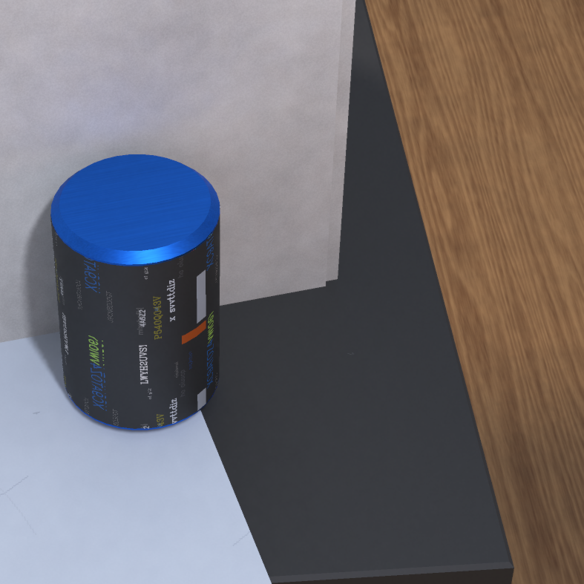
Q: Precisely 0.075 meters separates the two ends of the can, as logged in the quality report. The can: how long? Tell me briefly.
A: It's 0.075 meters long.
